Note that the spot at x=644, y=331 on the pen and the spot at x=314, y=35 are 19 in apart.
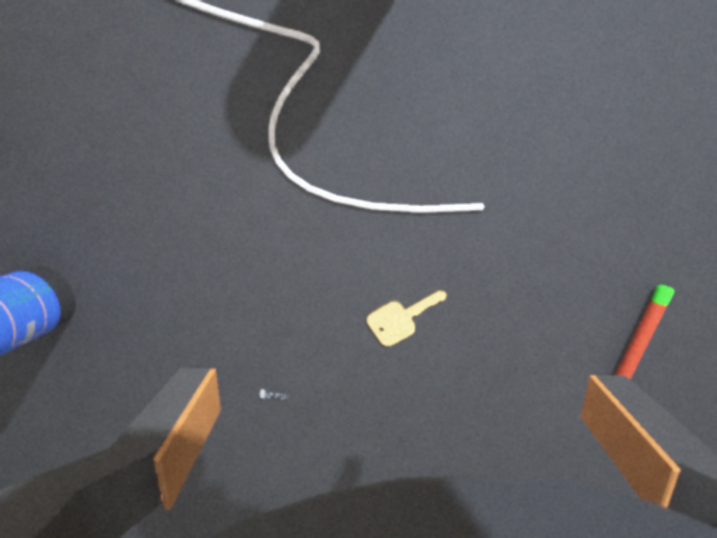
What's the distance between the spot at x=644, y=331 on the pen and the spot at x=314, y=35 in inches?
19

